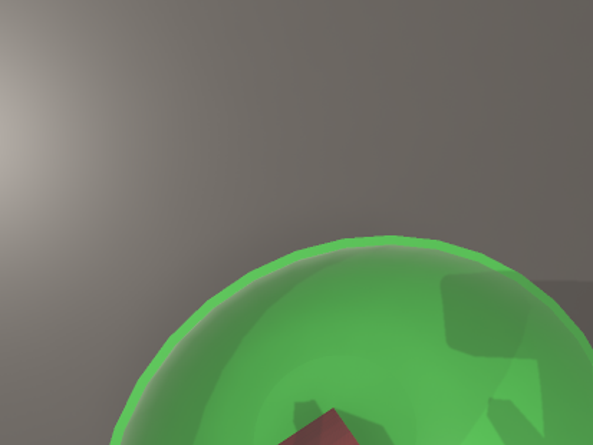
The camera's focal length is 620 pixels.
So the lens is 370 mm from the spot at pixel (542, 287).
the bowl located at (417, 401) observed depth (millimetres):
352
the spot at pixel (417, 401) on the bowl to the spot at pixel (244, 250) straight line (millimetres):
133
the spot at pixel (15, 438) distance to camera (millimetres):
323
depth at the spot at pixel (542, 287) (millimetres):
370
